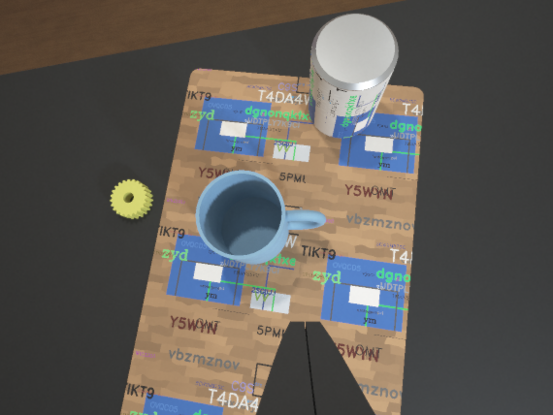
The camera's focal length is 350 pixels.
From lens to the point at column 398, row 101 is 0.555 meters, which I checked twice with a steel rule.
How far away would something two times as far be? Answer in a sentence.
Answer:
Going by the figure you gave, it's 1.11 meters.
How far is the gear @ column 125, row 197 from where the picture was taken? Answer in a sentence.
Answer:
It's 0.538 meters away.
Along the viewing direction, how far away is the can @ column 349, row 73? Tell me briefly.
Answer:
0.406 meters from the camera.
